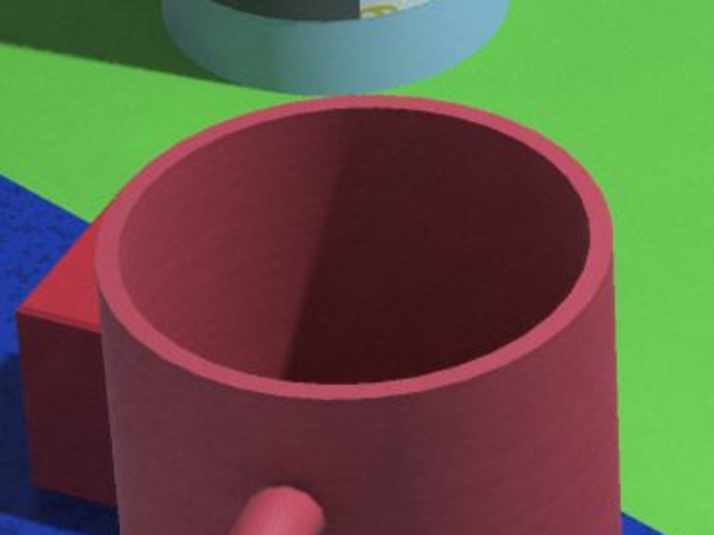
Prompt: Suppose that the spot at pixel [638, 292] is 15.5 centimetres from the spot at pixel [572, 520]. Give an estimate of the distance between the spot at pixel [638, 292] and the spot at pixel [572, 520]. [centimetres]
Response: 15.5 centimetres

